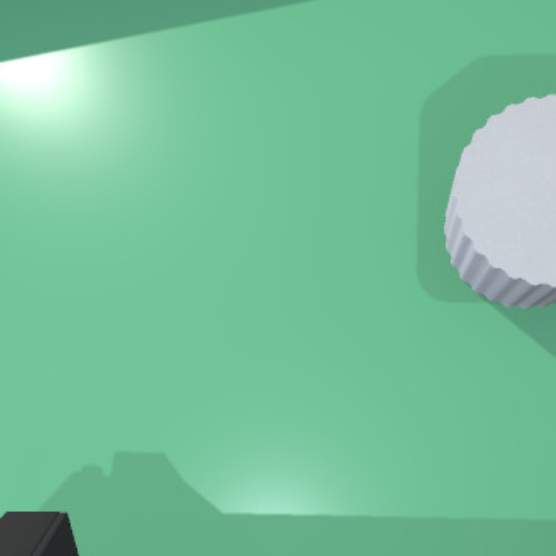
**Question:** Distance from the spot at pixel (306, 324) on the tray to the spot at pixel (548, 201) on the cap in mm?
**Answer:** 55 millimetres

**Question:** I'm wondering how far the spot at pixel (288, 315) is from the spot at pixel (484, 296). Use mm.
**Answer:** 42 millimetres

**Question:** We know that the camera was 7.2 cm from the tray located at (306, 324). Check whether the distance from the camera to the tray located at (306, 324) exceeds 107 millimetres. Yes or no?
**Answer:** no

